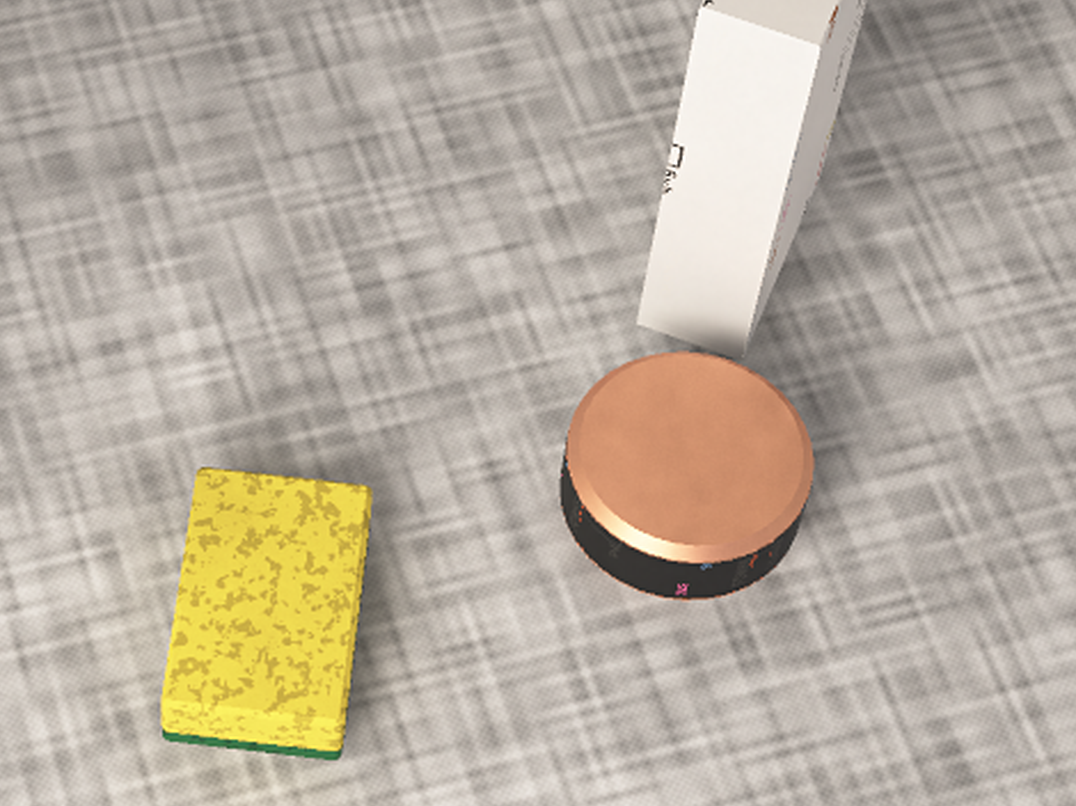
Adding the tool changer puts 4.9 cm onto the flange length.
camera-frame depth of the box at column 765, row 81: 106.3 cm
